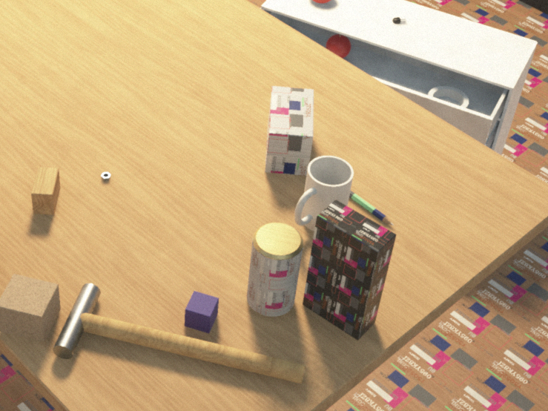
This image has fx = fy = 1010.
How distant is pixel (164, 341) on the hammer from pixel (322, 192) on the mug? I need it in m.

0.32

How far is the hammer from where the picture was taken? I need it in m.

1.31

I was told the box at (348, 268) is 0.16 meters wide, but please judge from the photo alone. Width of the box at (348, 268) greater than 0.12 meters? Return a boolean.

False

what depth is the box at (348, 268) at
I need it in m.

1.29

